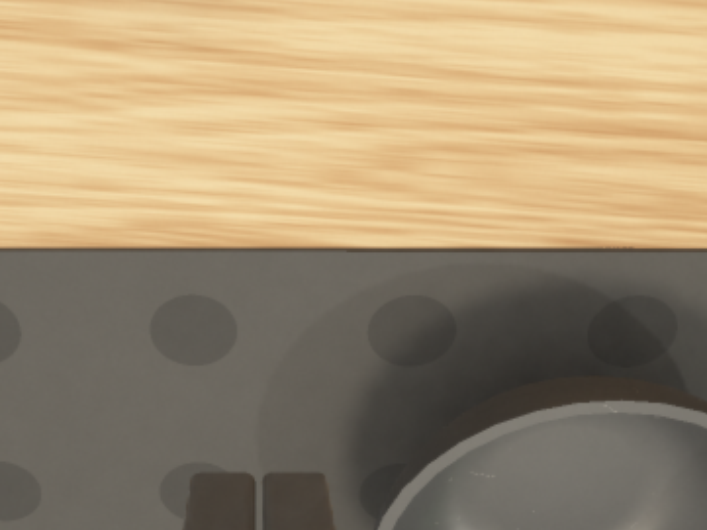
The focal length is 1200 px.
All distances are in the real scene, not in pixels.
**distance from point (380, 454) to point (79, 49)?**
4.7 in.

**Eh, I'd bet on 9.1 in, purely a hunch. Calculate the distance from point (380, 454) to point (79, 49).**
4.7 in.

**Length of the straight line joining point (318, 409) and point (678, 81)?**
4.2 in.

